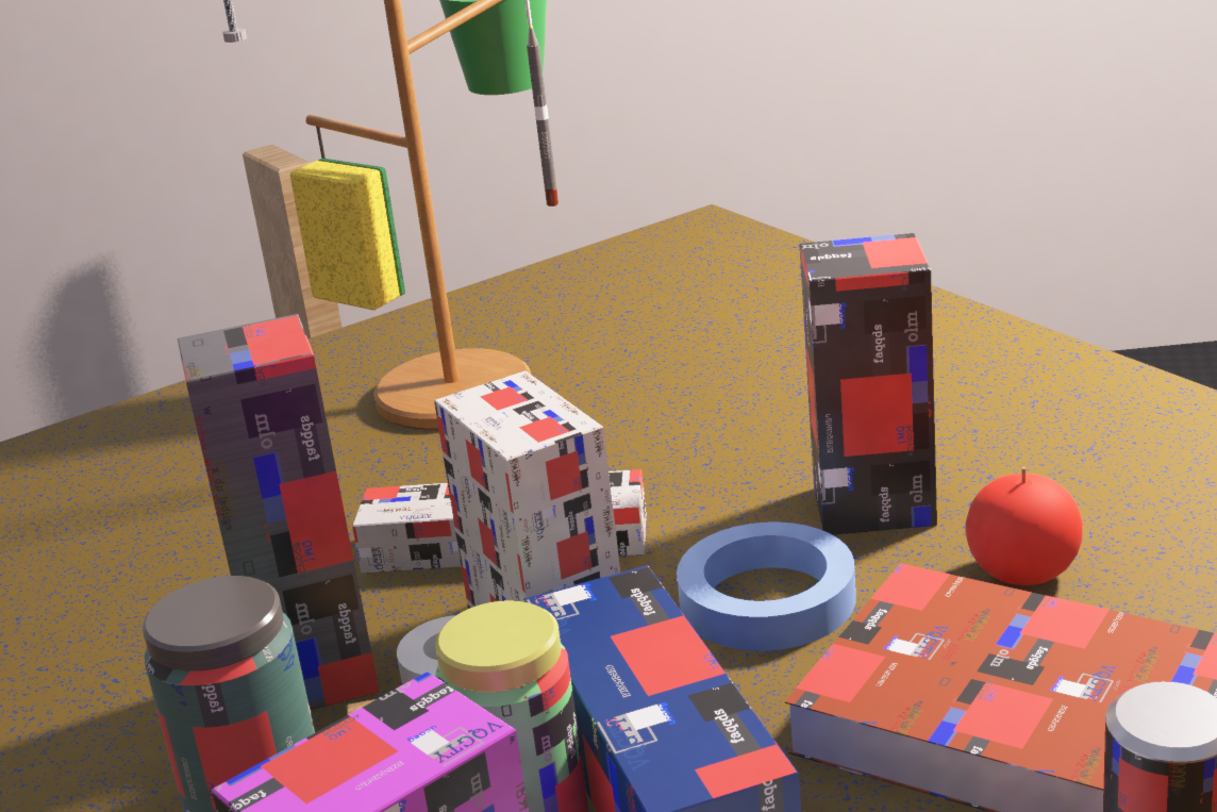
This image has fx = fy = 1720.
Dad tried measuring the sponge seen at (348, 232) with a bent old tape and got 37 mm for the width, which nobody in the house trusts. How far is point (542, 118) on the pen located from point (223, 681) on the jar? 499 mm or so.
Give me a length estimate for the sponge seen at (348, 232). close to 114 mm
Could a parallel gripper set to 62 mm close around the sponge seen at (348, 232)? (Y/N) N.
